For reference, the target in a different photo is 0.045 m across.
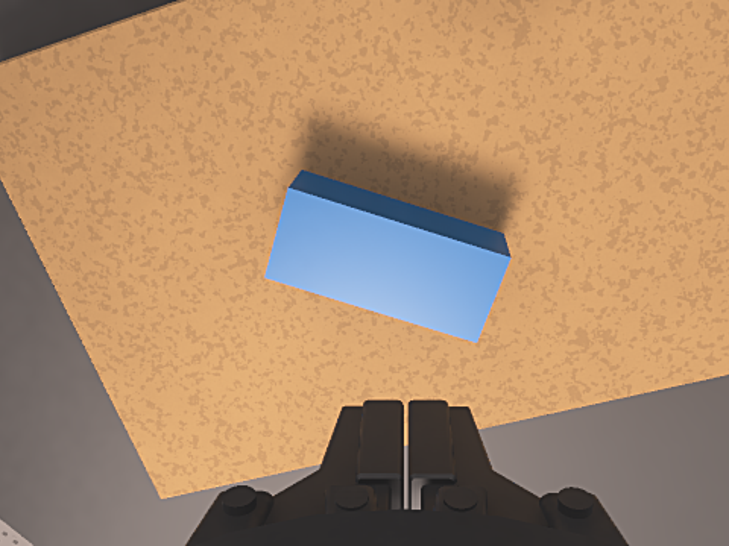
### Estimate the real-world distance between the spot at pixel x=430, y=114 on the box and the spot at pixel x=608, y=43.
About 0.051 m, straight-line.

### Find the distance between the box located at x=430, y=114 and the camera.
0.202 m from the camera.

